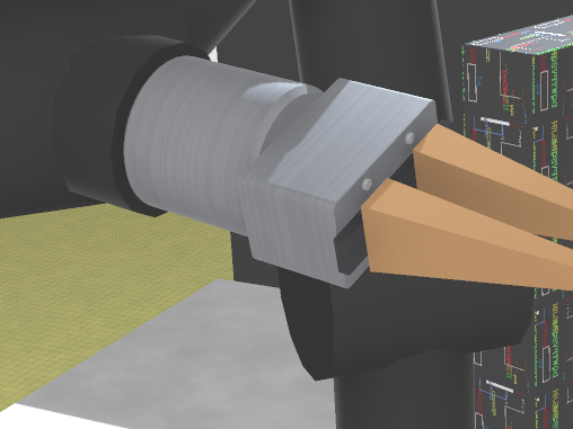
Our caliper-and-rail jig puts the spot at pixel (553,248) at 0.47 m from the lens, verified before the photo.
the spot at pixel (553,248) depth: 0.47 m
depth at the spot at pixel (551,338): 0.79 m
